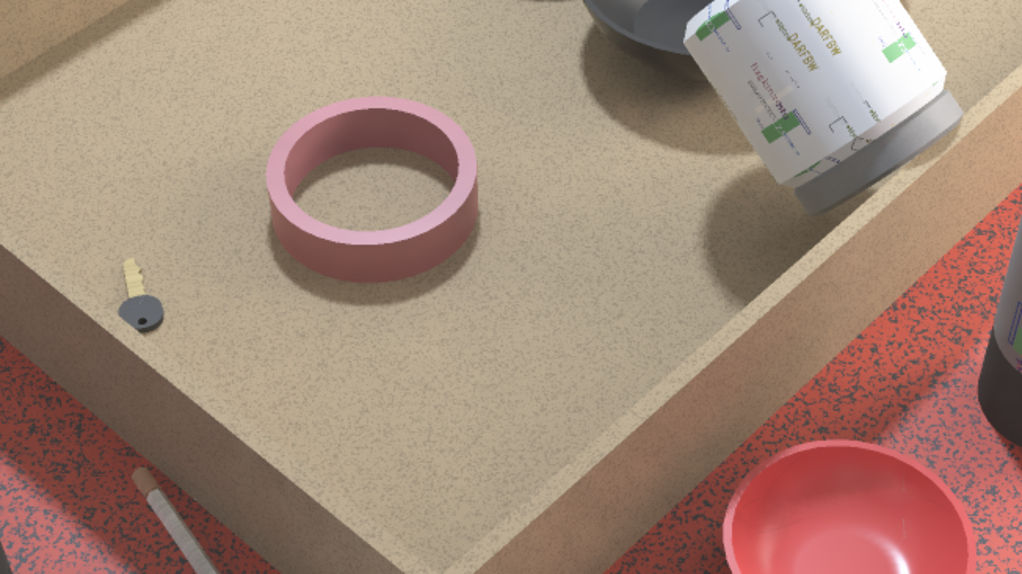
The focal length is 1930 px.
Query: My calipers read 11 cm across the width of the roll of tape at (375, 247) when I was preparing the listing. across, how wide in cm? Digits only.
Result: 11
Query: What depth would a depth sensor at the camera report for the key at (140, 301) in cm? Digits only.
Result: 100.1
